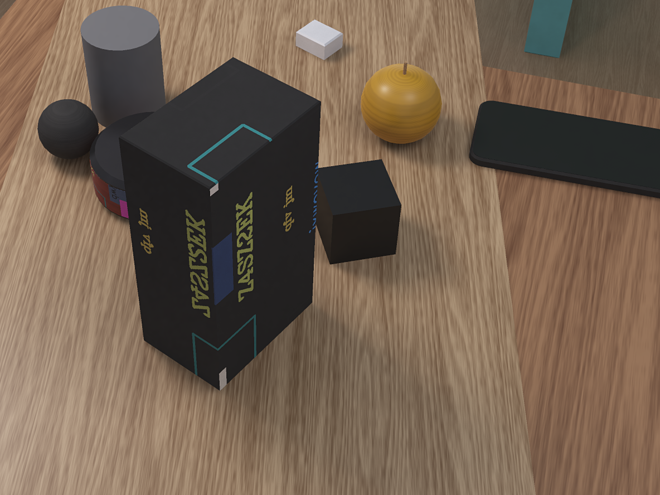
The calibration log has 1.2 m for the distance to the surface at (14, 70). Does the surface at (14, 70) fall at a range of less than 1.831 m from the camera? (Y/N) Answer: Y
